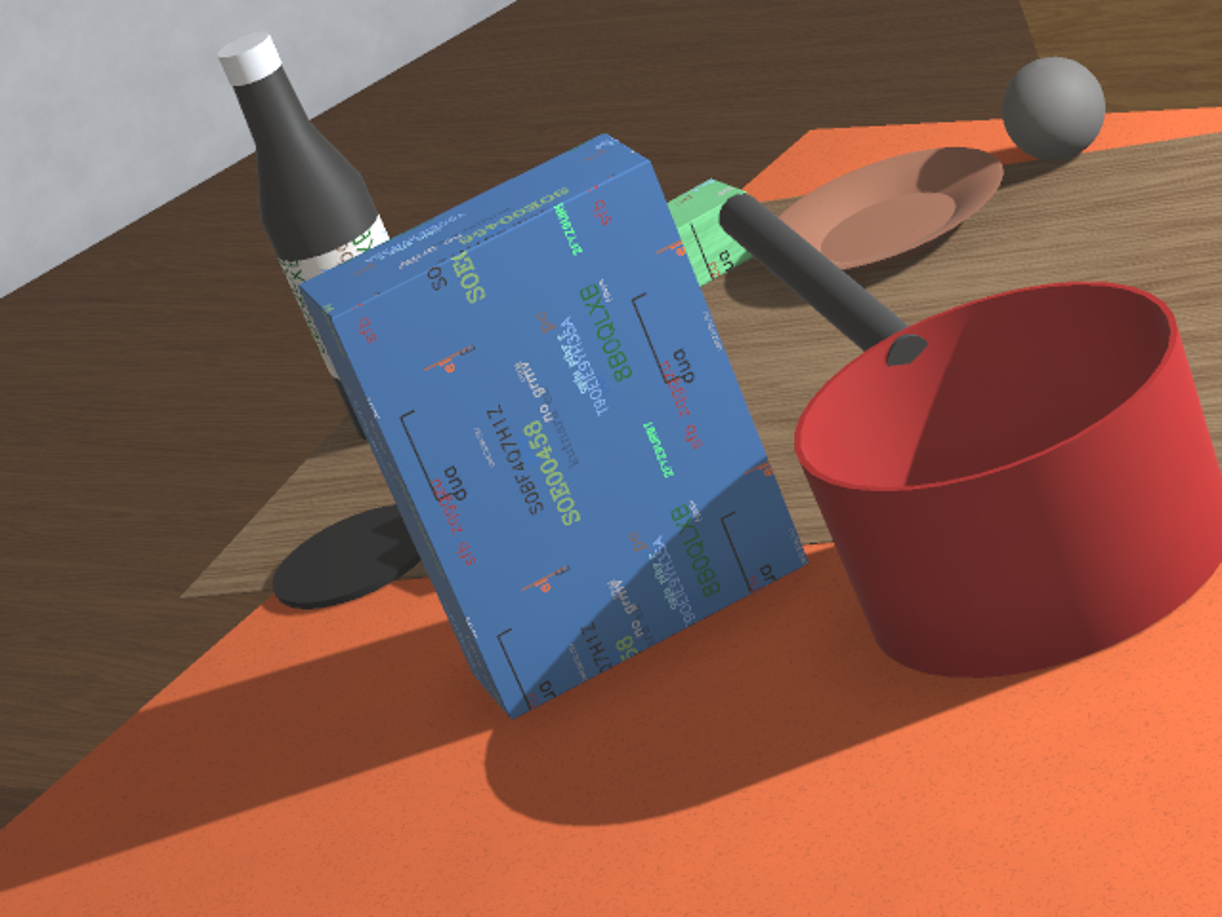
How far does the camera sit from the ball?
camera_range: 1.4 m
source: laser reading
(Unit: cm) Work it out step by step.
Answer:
Distance = 140.0 cm (as stated)
No estimate is needed, so the answer is 140.0 cm.
